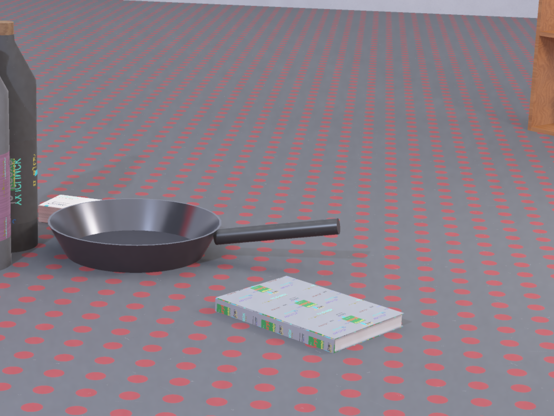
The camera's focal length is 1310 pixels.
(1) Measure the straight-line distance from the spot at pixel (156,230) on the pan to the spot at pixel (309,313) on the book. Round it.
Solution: 0.4 m
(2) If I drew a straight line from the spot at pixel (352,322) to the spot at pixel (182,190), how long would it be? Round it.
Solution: 0.7 m
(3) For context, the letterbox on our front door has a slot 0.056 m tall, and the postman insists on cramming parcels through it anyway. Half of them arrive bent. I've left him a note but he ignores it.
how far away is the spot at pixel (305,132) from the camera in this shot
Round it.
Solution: 2.6 m
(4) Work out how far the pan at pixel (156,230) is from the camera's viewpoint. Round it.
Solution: 1.9 m
